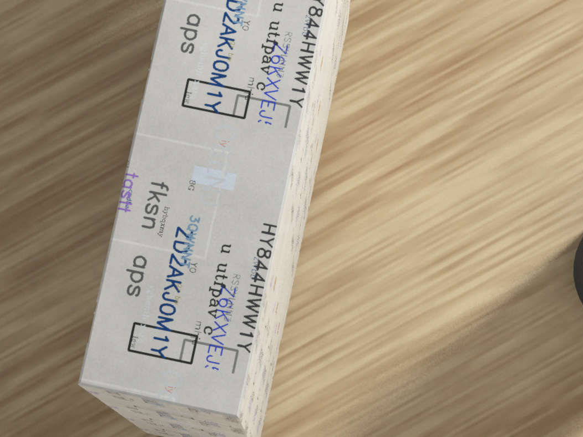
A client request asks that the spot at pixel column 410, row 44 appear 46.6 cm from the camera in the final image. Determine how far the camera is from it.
99.7 cm
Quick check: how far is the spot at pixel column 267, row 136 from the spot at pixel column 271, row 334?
15.8 cm
